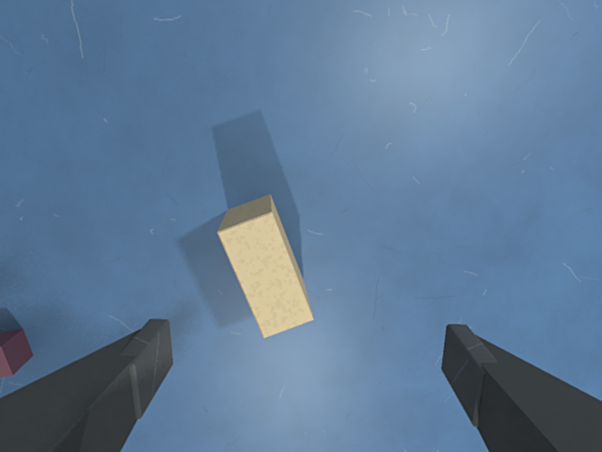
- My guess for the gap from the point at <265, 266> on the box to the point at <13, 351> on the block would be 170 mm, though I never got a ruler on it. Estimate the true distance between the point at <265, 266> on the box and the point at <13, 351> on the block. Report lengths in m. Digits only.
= 0.194
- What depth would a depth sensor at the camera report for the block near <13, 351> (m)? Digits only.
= 0.246
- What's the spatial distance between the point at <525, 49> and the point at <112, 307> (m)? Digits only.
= 0.341
